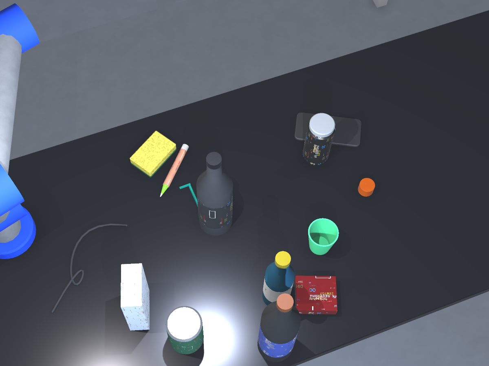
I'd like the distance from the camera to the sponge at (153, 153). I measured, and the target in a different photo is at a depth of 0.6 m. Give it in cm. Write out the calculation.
True size ~ 10.1 cm
Edge pixels: (139, 169), (167, 138)
Size in the image = sqrt((167 - 139)**2 + (169 - 138)**2) = 42 px
Focal length ~ 770 px
Depth = focal length * true size / size in the image = 770 * 10.1 / 42 = 185.2 cm
